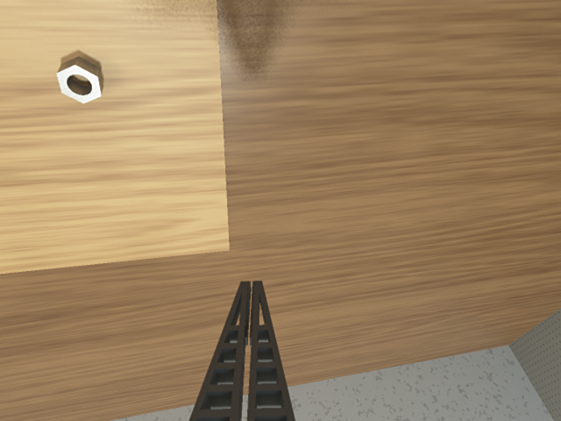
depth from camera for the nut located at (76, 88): around 19.5 cm
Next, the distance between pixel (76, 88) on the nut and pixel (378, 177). around 22.9 cm
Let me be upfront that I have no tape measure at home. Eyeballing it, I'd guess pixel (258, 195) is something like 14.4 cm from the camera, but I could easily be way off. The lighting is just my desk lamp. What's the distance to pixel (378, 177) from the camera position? around 30.4 cm
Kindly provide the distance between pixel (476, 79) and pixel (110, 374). around 58.5 cm
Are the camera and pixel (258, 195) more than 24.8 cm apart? yes
